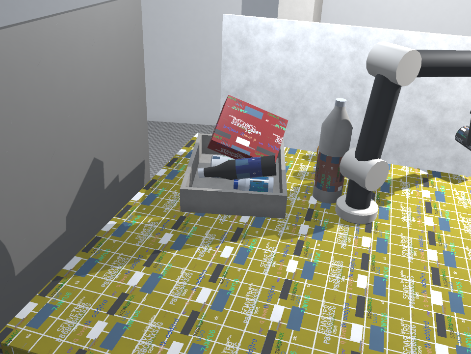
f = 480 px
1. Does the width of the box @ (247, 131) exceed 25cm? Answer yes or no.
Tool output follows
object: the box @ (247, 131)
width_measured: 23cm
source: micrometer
No
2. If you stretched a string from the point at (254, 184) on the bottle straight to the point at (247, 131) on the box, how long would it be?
19cm
